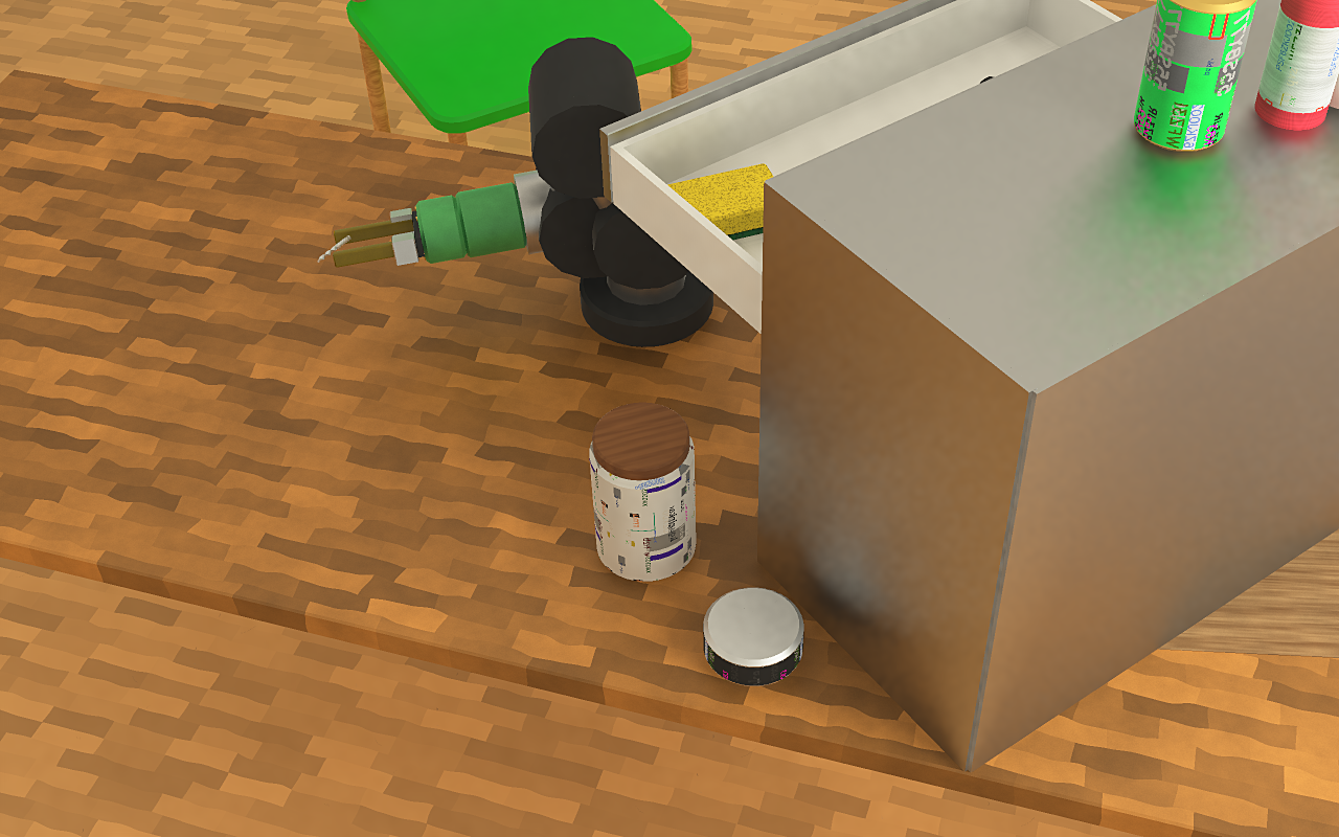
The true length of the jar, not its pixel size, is 0.16 m.
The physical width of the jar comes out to 0.09 m.
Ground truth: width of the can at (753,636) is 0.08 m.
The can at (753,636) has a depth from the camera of 1.37 m.
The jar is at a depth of 1.37 m.
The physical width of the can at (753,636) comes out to 0.08 m.
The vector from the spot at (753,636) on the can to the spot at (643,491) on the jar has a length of 0.15 m.
